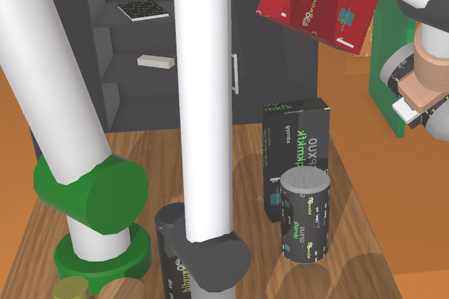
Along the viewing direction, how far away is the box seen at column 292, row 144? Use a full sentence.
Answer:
The distance between the lens and the box seen at column 292, row 144 is 874 millimetres.
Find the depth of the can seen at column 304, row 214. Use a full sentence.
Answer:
The can seen at column 304, row 214 has a depth from the camera of 801 millimetres.
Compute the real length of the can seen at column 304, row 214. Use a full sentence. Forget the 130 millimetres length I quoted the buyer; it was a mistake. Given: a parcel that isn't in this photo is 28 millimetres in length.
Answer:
The true length of the can seen at column 304, row 214, not its pixel size, is 132 millimetres.
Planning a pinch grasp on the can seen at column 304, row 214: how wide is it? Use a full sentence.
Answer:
The can seen at column 304, row 214 has a width of 64 millimetres.
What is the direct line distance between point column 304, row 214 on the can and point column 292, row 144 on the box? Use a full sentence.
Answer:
The distance from point column 304, row 214 on the can to point column 292, row 144 on the box is 120 millimetres.
